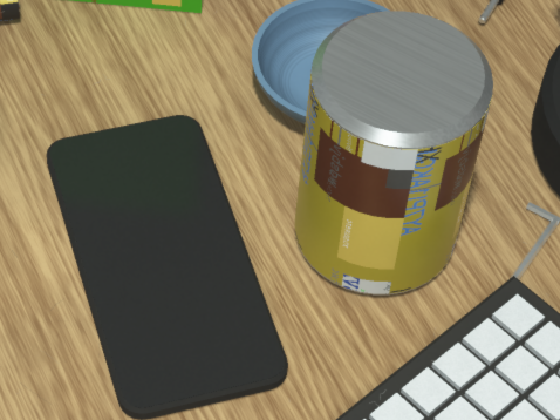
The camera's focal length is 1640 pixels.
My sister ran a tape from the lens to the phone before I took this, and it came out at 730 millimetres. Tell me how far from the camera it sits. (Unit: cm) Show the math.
Distance = 73.0 cm (as stated)
So the depth is 73.0 cm.
